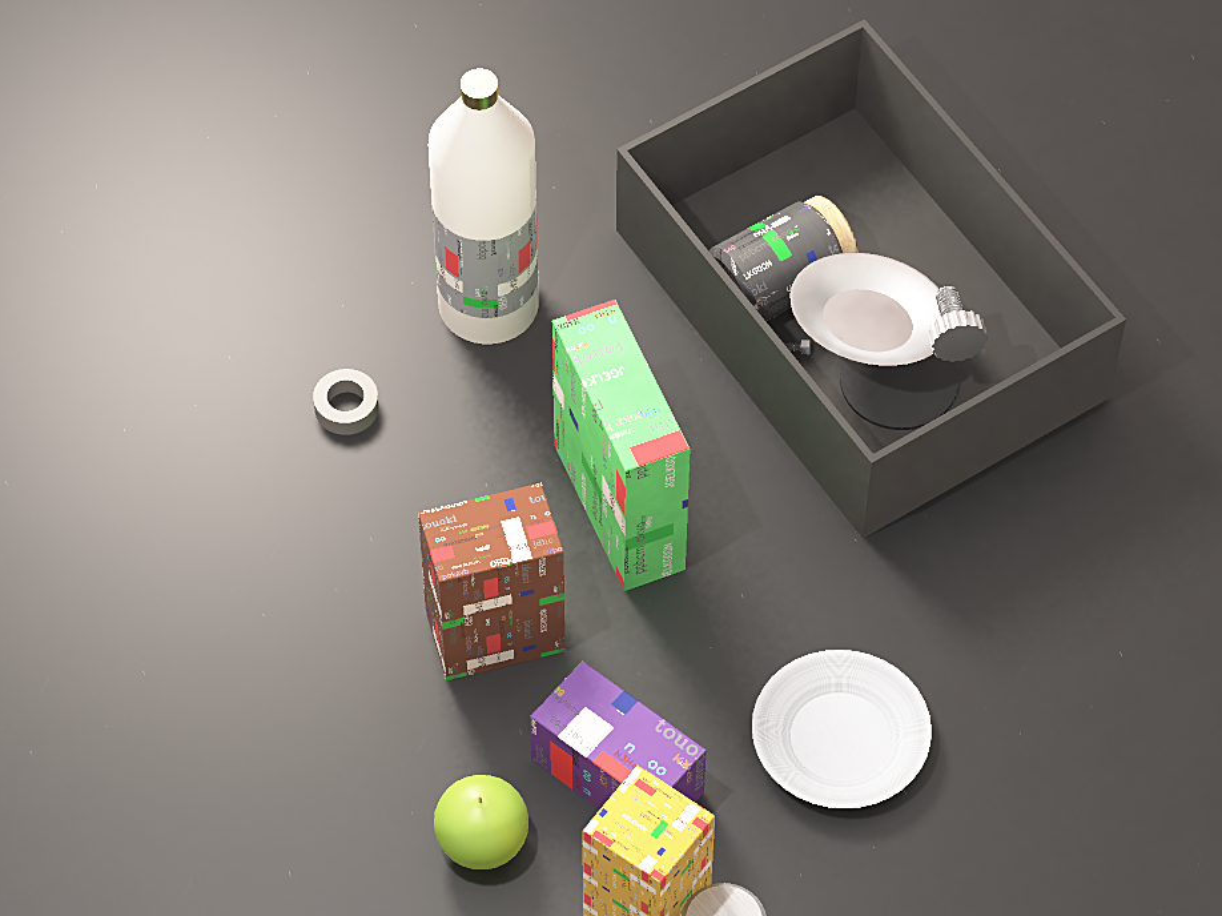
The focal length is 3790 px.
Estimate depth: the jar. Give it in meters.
3.3
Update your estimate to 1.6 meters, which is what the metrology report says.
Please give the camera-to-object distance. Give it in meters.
1.6
